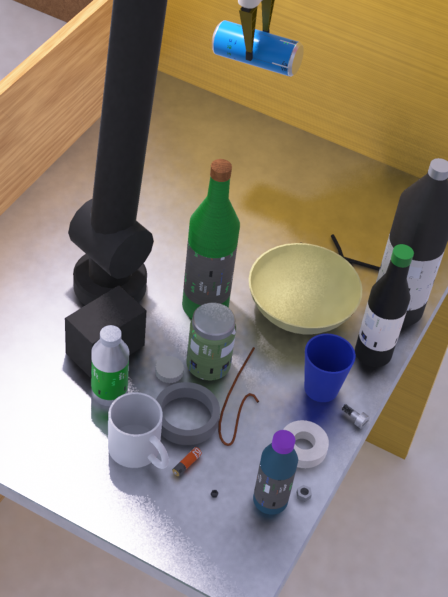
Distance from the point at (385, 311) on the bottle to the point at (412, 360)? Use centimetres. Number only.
76
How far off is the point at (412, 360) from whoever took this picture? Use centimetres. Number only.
242
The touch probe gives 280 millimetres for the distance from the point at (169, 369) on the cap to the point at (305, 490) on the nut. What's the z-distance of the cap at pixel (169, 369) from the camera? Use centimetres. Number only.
172
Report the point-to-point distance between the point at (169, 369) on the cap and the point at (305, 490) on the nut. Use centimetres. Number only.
28
